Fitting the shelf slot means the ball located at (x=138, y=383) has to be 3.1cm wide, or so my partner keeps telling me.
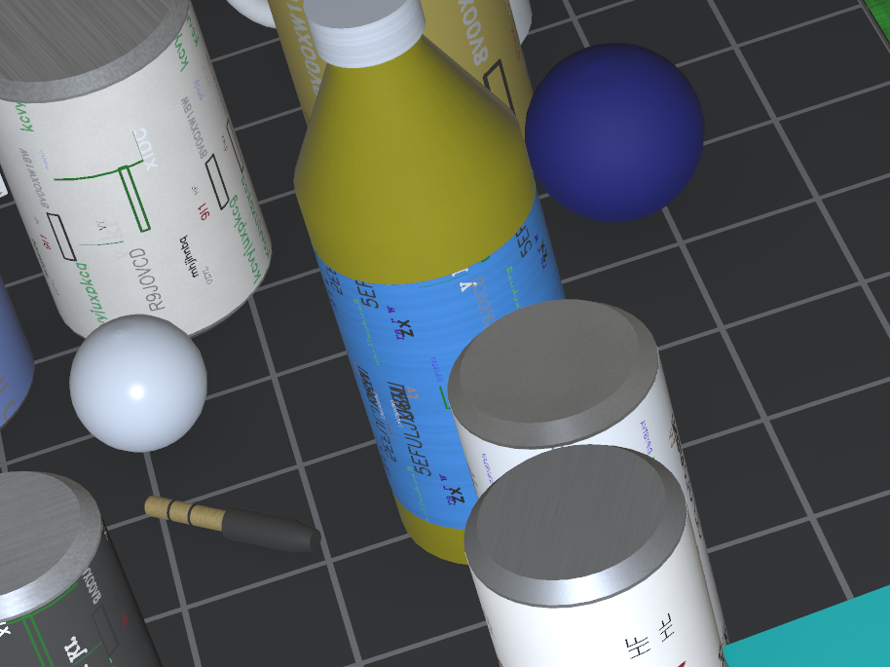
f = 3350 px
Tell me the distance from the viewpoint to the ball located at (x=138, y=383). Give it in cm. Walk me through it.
Physical span ≈ 4.2 cm
Endpoints: (81, 345), (195, 421)
Span in pixels = √((195 - 81)² + (421 - 345)²) = 137 px
Distance from the camera = focal length · physical span / span in pixels = 3350 · 4.2 / 137 = 102.7 cm
